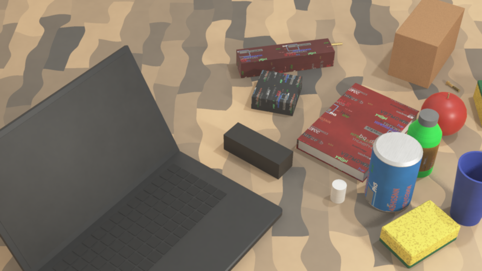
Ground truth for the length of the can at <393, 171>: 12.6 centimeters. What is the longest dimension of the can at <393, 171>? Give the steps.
Actual span = 12.6 cm (as stated)
Answer: 12.6 cm
